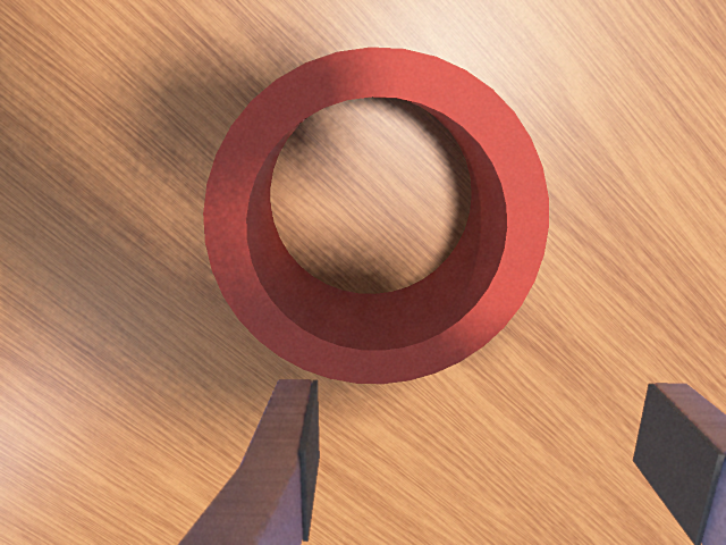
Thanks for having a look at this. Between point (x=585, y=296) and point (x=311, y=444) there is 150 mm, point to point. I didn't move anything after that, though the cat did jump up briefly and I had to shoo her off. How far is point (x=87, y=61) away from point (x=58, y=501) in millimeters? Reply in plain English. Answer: Straight line: 191 mm.
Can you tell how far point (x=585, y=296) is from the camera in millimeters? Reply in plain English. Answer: 209 mm from the camera.
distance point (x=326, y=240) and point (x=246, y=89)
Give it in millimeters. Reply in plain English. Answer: I get 60 mm.
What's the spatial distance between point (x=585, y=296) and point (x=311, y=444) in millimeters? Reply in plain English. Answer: 150 mm
